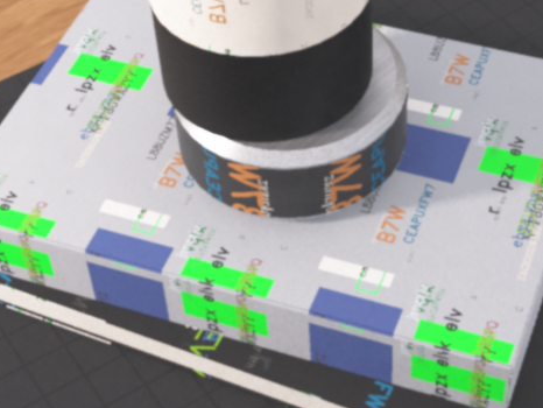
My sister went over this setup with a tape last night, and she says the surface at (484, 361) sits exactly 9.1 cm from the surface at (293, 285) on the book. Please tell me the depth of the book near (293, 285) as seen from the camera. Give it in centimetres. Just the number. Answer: 61.4
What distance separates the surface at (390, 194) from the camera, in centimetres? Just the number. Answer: 64.7
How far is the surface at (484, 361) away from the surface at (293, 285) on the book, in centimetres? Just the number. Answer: 9.1
